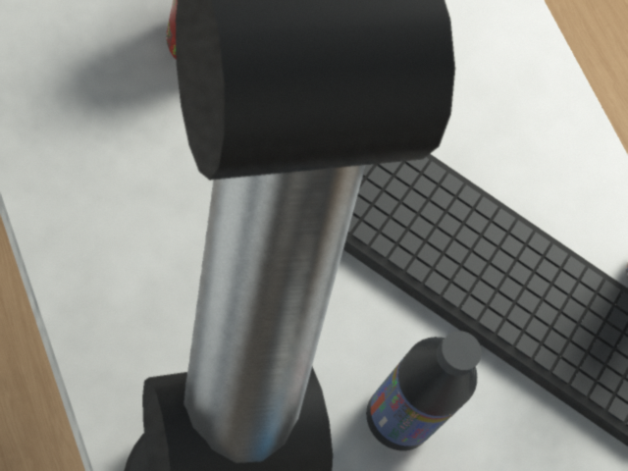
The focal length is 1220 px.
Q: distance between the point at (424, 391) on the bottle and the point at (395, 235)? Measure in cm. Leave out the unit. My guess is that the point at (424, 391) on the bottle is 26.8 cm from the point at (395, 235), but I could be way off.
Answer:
20.7
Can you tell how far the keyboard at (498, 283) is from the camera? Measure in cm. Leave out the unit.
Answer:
107.3
